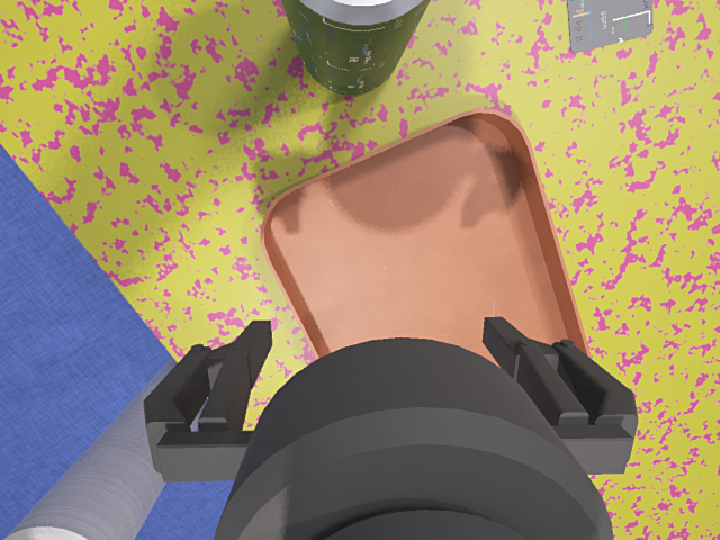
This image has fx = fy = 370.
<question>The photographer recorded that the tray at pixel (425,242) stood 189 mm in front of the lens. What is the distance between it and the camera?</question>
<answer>189 mm</answer>
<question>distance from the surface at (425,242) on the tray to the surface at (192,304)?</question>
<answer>125 mm</answer>
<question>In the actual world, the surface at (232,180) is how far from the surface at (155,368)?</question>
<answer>897 mm</answer>
